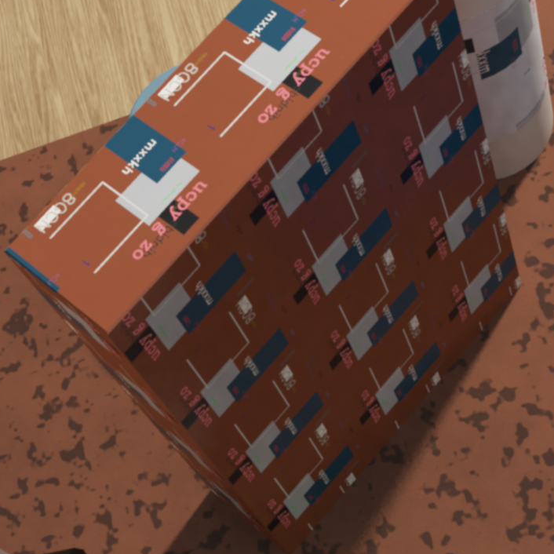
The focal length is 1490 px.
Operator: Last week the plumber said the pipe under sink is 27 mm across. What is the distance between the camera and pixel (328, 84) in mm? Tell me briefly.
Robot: Maybe 557 mm.
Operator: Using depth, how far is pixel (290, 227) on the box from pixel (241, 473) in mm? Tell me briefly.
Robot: About 140 mm.
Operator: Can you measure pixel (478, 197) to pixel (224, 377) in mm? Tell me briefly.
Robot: Somewhere around 168 mm.
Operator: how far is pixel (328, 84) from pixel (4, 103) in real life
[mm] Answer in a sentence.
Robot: They're about 1270 mm apart.
